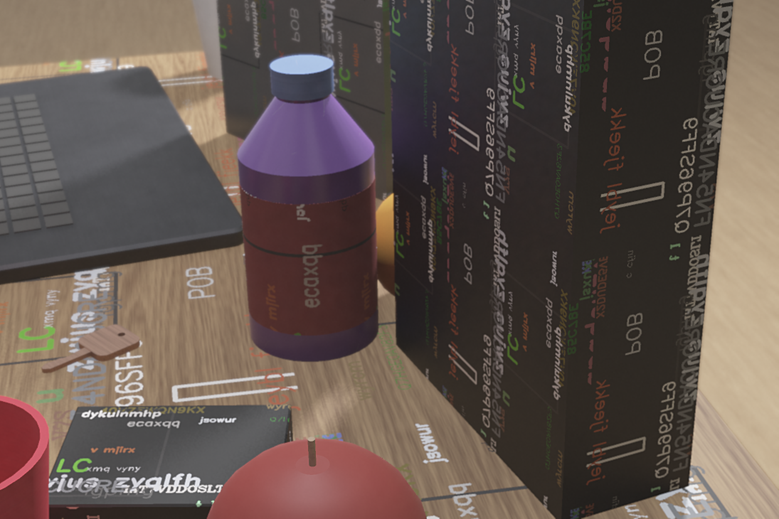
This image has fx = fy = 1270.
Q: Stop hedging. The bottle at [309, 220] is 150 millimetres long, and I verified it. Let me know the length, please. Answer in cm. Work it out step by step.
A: Real span ~ 15.0 cm (given)
Answer: 15.0 cm
